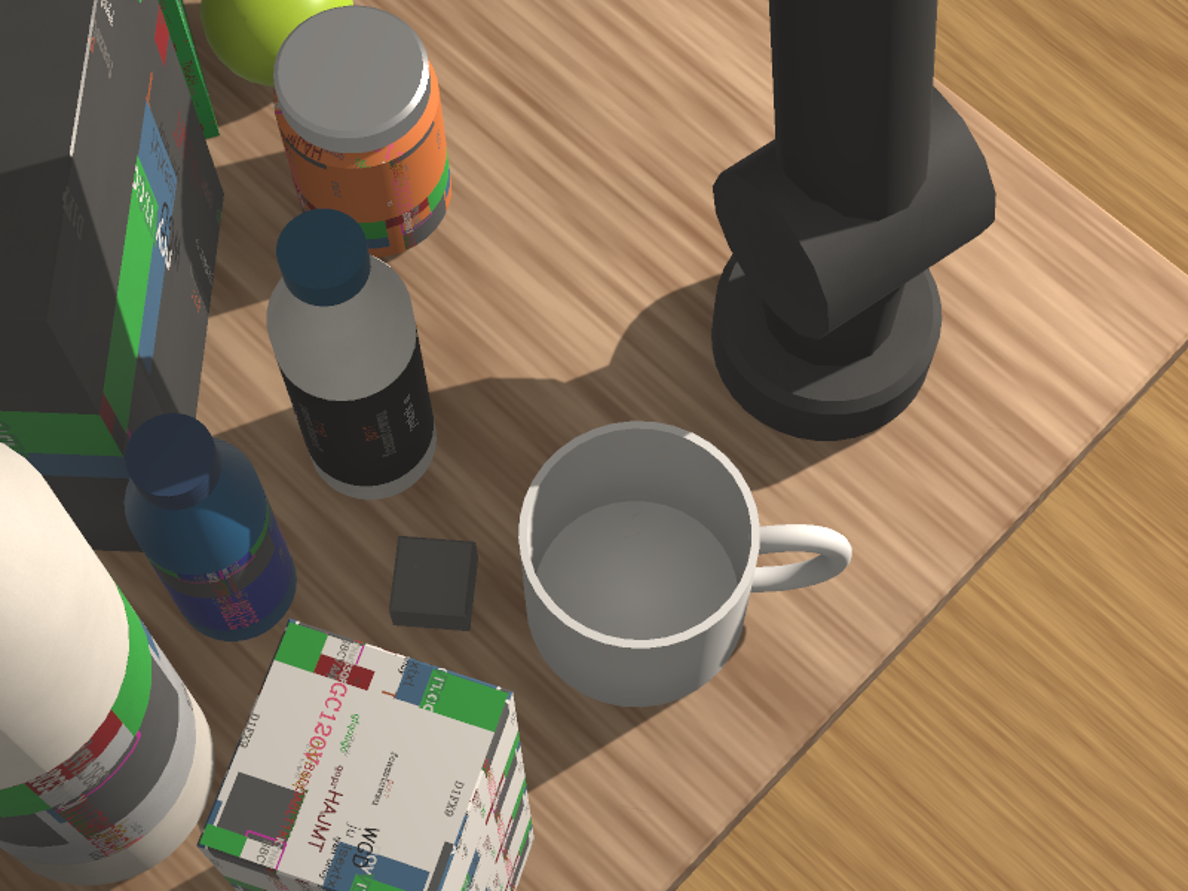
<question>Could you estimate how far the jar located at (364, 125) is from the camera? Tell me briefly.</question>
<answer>The jar located at (364, 125) sits 78 centimeters from the camera.</answer>
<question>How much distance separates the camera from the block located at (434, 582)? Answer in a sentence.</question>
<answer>The block located at (434, 582) is at a depth of 79.4 centimeters.</answer>
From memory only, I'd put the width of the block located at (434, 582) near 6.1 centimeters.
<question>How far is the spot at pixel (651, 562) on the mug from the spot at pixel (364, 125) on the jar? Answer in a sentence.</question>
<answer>In the real scene, the spot at pixel (651, 562) on the mug and the spot at pixel (364, 125) on the jar are separated by 20.2 centimeters, point to point.</answer>
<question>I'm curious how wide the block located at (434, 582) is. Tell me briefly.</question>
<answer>Edge to edge, the block located at (434, 582) spans 3.1 centimeters.</answer>
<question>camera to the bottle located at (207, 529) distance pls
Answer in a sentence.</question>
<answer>The bottle located at (207, 529) has a depth from the camera of 71.1 centimeters.</answer>
